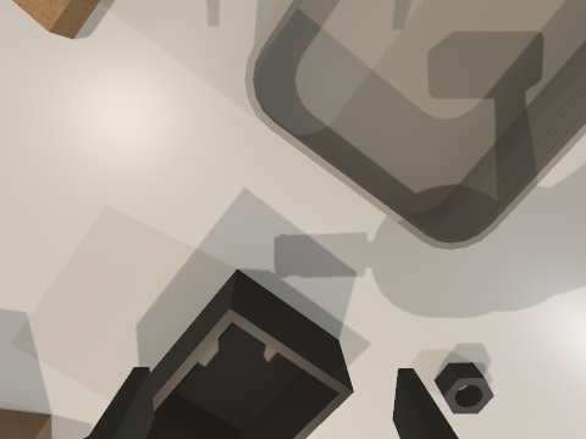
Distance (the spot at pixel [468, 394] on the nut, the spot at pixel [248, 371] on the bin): 6.6 inches
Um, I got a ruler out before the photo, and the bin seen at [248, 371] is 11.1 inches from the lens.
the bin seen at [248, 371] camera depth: 11.1 inches
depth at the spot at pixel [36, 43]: 8.3 inches
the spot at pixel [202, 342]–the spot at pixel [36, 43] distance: 7.7 inches
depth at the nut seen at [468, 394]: 11.6 inches
